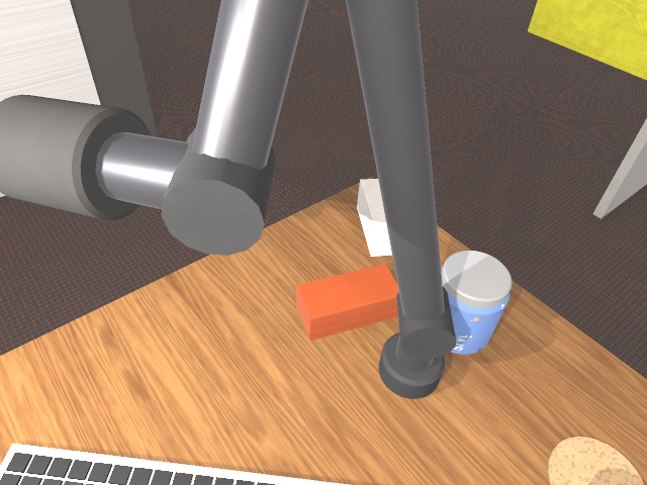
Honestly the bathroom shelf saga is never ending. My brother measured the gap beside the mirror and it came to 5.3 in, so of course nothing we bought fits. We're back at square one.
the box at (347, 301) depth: 22.8 in
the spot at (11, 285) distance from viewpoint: 58.5 in
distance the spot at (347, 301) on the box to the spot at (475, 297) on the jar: 5.7 in
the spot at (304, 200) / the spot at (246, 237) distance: 61.7 in
